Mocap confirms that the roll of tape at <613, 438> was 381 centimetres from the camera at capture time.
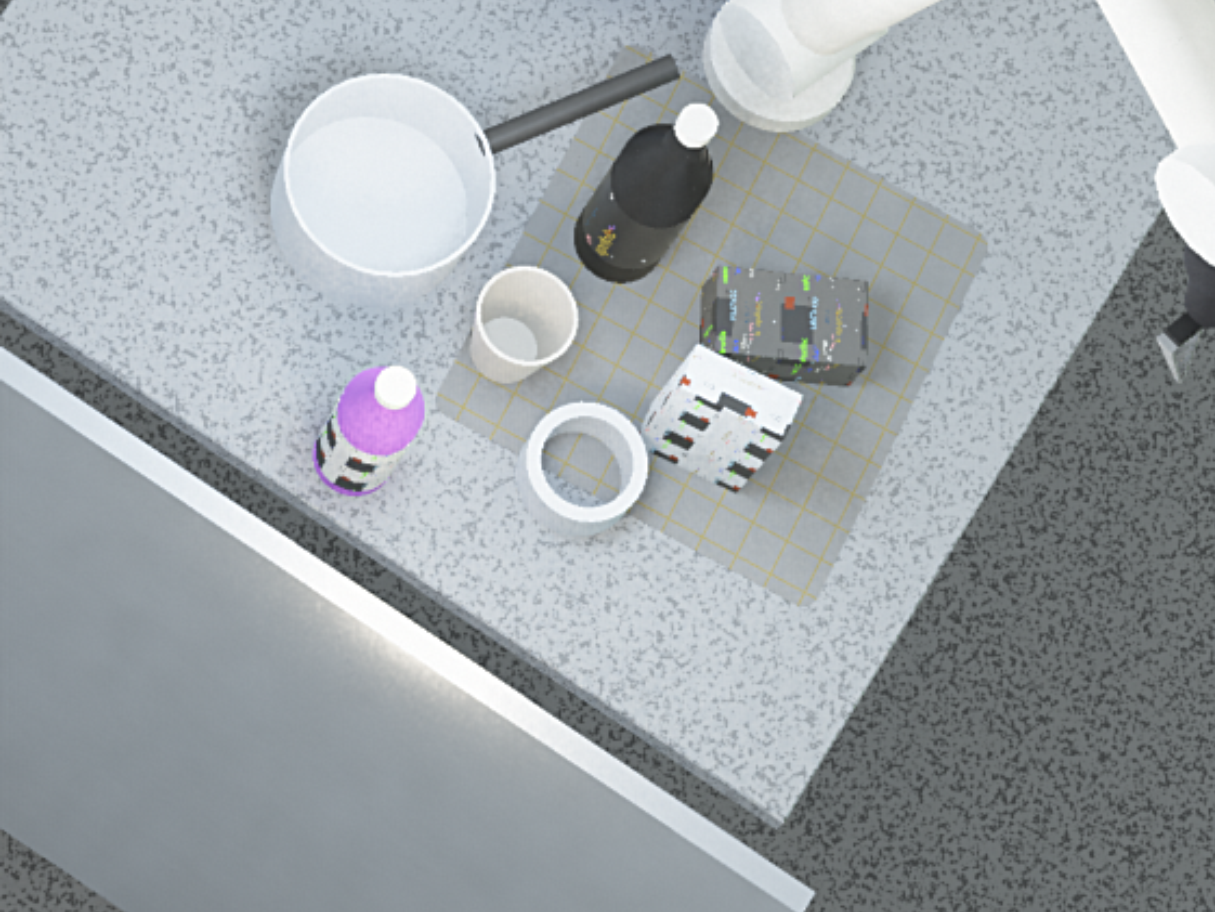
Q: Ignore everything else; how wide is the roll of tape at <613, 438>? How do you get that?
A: Distance from the camera ~ 381.0 cm, as given
Edge pixels: (533, 516), (628, 421)
Size in the image = sqrt((628 - 533)**2 + (516 - 421)**2) = 134 px
Focal length ~ 5200 px
True size = distance from the camera * size in the image / focal length = 381.0 * 134 / 5200 = 9.8 cm
